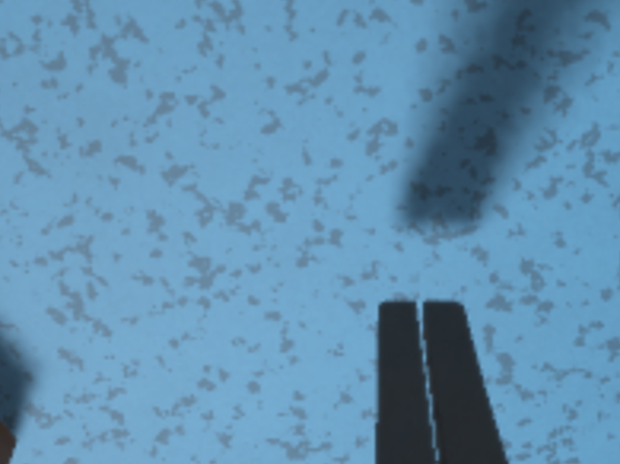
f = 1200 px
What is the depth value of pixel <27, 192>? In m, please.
Approx. 0.143 m
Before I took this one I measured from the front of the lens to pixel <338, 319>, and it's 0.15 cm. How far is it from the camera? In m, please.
Roughly 0.151 m. The 0.15 cm figure must have the wrong number or unit.
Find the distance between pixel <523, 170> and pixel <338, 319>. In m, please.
Approx. 0.03 m
